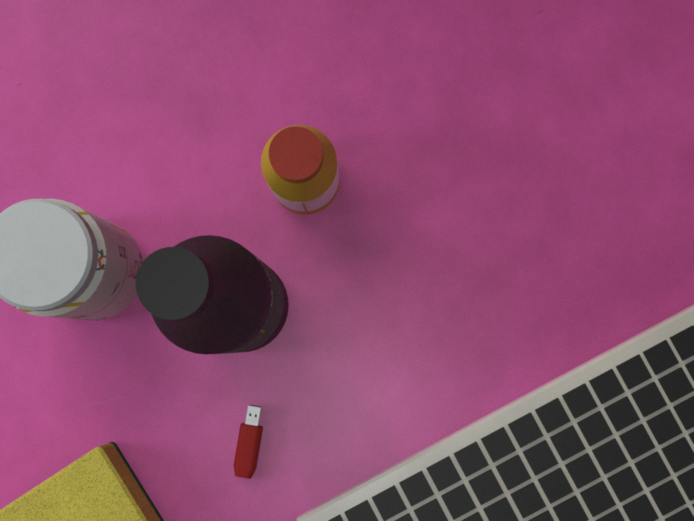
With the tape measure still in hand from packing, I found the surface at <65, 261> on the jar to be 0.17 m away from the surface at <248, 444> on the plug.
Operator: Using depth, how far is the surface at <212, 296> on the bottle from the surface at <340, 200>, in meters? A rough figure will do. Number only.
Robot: 0.23
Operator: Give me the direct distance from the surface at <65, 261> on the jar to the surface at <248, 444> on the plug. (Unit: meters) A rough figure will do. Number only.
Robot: 0.17
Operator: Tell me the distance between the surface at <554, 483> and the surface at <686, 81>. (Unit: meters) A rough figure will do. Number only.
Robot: 0.27
